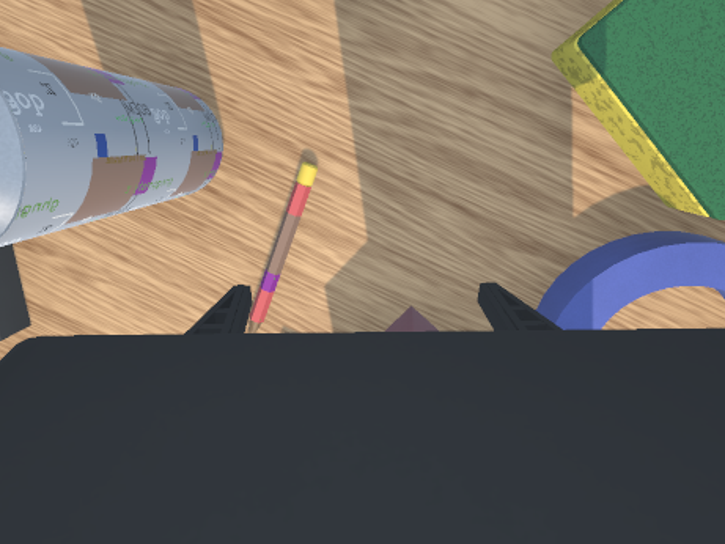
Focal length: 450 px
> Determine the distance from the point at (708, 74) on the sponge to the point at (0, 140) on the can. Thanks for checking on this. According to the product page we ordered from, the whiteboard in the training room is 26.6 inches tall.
~8.6 inches
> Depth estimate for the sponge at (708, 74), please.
~6.6 inches
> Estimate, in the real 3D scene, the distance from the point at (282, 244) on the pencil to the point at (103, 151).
~4.3 inches
